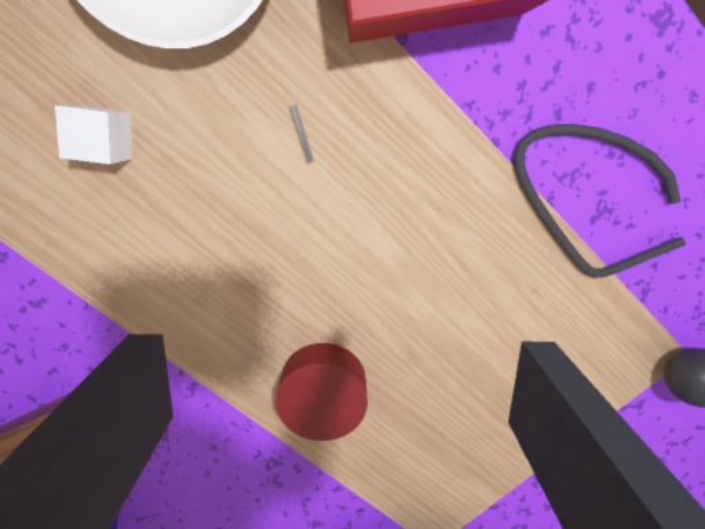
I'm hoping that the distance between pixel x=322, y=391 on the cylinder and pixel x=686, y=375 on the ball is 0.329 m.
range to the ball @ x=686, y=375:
0.292 m.
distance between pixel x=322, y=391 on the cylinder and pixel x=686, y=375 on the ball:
0.24 m.
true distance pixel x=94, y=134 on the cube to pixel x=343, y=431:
0.237 m.
